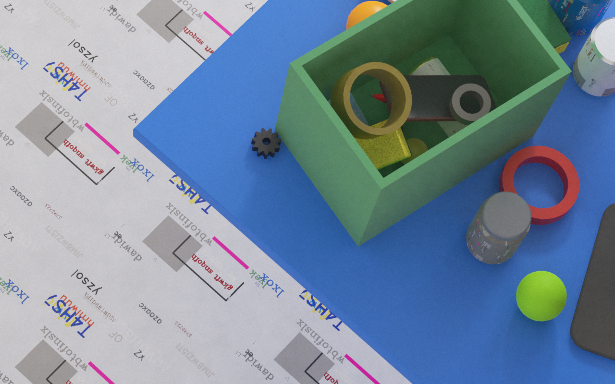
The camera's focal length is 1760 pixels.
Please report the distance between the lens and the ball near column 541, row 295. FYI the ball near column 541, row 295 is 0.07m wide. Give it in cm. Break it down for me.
Actual span = 7.0 cm, as given
Endpoints: (516, 295), (566, 295)
Span in pixels = 566 - 516 = 50 px
Distance from the camera = focal length × actual span / span in pixels = 1760 × 7.0 / 50 = 246.4 cm
